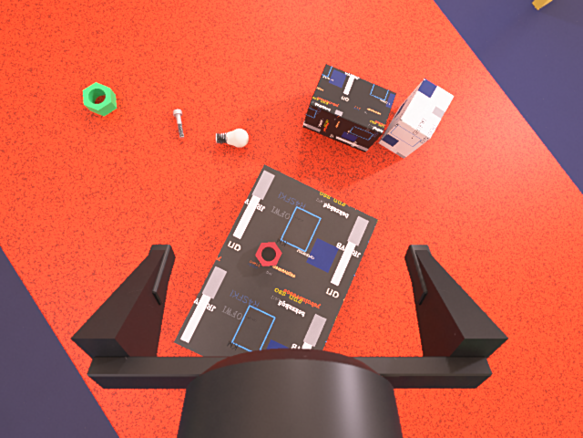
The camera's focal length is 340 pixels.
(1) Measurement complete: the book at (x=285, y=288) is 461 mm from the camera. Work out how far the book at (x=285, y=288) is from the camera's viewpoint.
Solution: 461 mm
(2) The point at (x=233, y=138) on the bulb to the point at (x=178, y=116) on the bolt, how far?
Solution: approximately 93 mm
